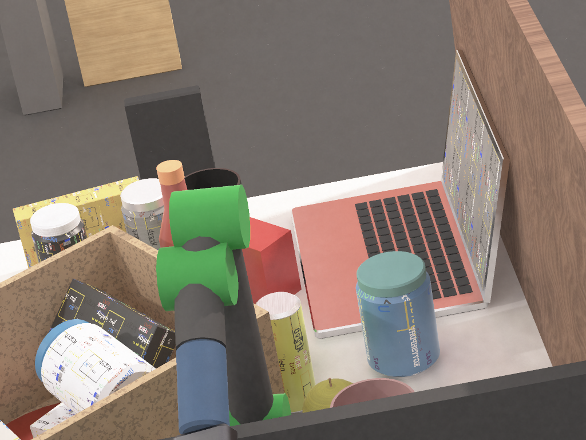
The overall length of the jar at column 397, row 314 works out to 0.5 feet.
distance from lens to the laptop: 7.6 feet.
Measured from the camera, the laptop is 7.6 feet away.
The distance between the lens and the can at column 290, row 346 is 6.5 feet.
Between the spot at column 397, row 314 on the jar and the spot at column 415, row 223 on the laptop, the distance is 1.1 feet.
